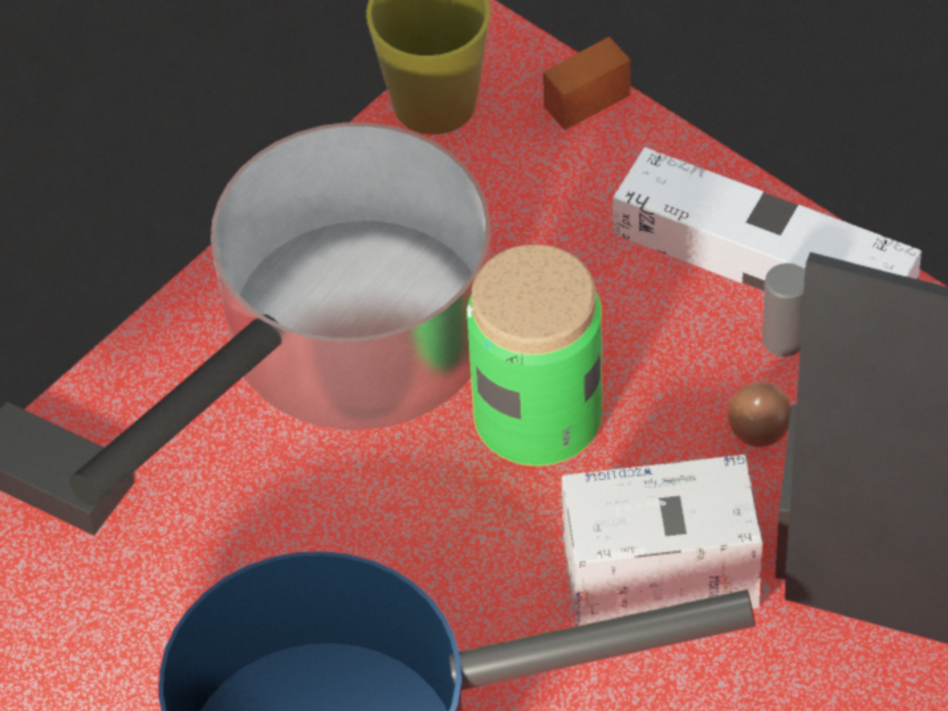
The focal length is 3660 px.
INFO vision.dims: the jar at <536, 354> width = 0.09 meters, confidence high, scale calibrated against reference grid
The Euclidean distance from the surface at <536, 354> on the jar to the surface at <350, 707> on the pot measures 0.27 meters.
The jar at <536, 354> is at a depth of 2.48 meters.
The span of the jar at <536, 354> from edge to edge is 0.09 meters.
